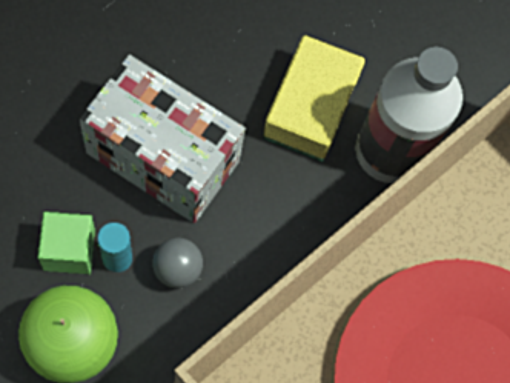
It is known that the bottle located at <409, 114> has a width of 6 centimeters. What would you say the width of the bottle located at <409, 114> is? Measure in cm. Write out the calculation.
True size ~ 6.0 cm (given)
No estimate is needed, so the answer is 6.0 cm.
